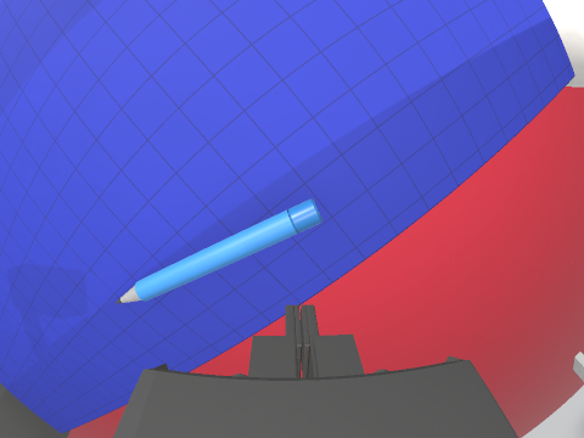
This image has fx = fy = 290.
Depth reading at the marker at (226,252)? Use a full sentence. The range from the camera to the marker at (226,252) is 14 centimetres.
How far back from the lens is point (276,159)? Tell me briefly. The camera sees point (276,159) at a depth of 13.8 centimetres.
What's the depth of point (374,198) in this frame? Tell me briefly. The scene depth at point (374,198) is 14.7 centimetres.
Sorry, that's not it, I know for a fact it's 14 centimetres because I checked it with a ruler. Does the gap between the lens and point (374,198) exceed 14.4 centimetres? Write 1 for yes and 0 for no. 0
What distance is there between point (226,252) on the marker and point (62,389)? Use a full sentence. The direct distance between point (226,252) on the marker and point (62,389) works out to 26.6 centimetres.
